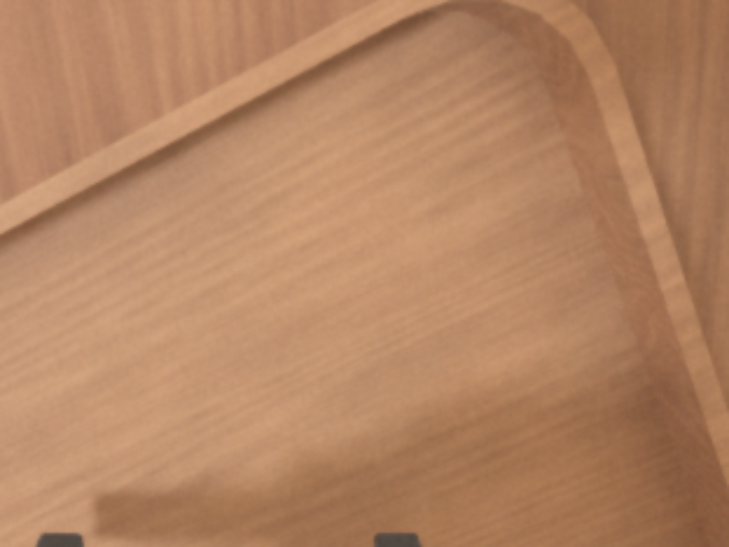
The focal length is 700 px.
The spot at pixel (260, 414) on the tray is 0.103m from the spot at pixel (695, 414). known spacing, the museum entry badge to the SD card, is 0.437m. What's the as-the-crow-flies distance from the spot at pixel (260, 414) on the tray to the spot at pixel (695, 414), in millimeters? 103
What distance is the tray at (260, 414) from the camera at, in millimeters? 179
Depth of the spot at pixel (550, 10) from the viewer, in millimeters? 146
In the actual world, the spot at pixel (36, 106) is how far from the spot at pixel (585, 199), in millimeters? 132
